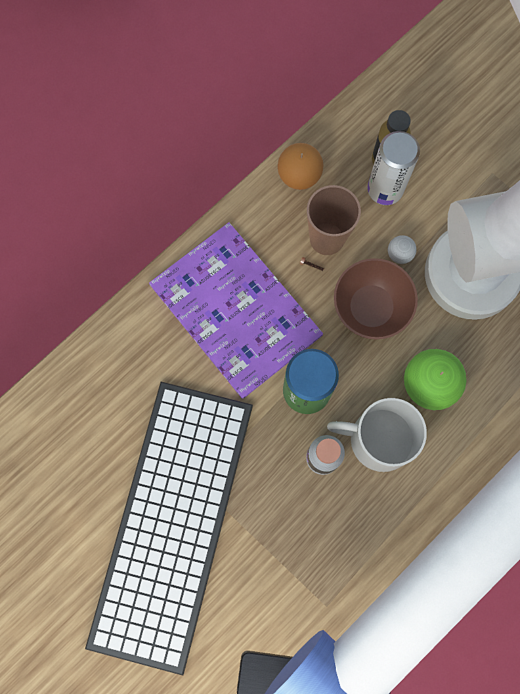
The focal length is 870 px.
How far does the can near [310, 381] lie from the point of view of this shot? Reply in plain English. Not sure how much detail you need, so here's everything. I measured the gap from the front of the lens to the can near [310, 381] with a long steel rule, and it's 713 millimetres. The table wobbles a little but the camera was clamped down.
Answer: The can near [310, 381] has a depth from the camera of 713 millimetres.
